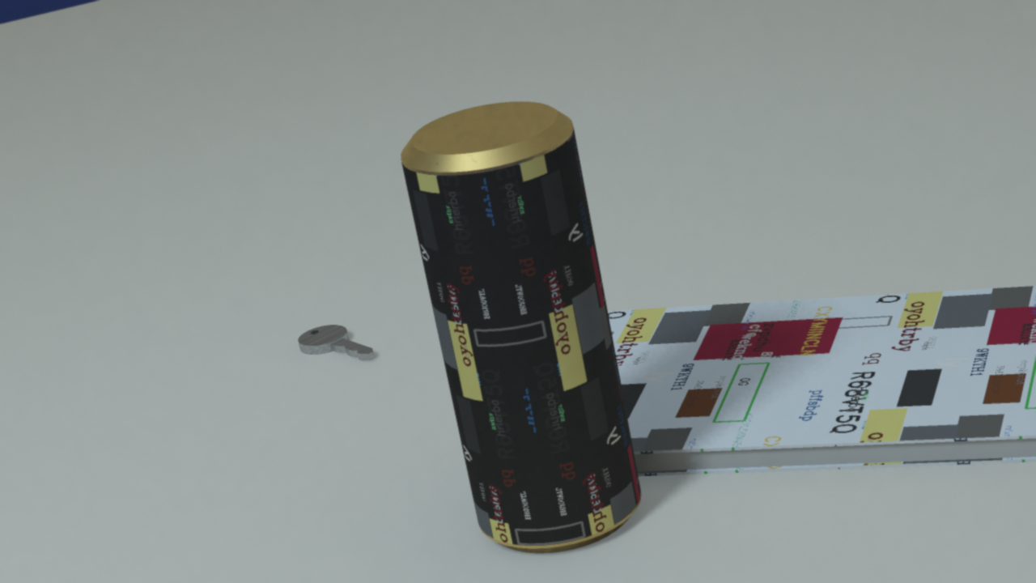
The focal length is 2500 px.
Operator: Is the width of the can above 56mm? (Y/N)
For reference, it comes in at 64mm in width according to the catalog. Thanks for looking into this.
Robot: Y.
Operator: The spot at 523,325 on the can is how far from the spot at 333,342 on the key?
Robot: 284mm.
